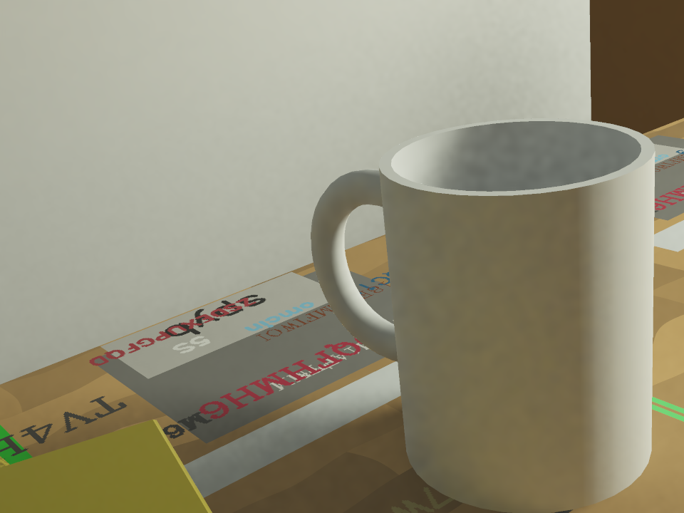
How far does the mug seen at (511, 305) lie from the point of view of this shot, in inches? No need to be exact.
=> About 8 inches
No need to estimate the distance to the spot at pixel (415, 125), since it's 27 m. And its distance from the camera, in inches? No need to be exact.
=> It looks closer to 27 inches, so I'd double-check that 27 m.
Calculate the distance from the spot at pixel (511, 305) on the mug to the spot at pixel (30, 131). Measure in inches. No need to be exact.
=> About 14 inches
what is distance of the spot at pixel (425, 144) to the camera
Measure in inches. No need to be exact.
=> About 10 inches
